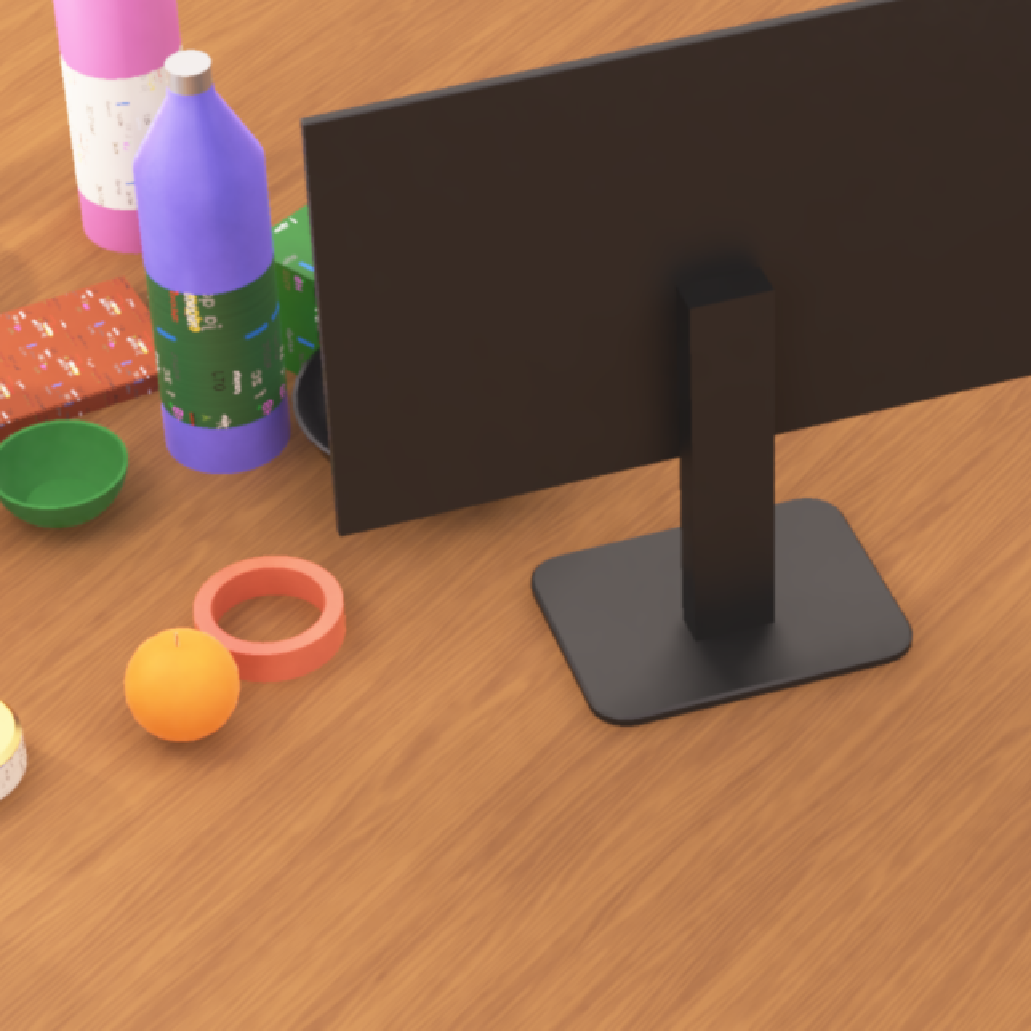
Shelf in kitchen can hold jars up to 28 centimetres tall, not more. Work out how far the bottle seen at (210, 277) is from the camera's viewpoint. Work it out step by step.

Real size ~ 8.7 cm
Edges: (144, 268), (273, 255)
Size in the image = sqrt((273 - 144)**2 + (268 - 255)**2) = 130 px
Focal length ~ 4010 px
Distance from the camera = focal length * real size / size in the image = 4010 * 8.7 / 130 = 268.4 cm
